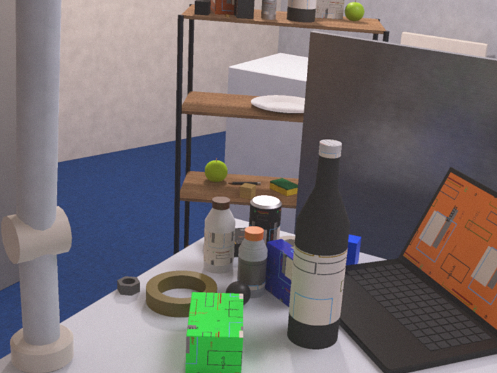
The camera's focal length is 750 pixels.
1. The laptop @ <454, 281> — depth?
49.2 inches
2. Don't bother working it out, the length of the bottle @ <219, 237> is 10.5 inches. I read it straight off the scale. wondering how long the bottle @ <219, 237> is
10.5 inches
